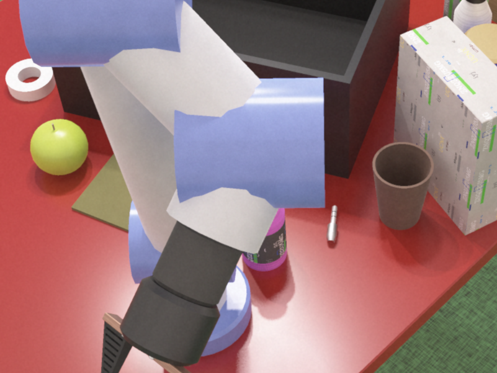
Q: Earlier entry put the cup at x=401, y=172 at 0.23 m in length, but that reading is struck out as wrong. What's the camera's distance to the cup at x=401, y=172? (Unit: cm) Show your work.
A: Actual size ≈ 10.7 cm
Endpoints: (402, 142), (402, 229)
Size in pixels = 229 - 142 = 87 px
Focal length ≈ 1070 px
Distance from the camera = focal length × actual size / size in pixels = 1070 × 10.7 / 87 = 131.6 cm
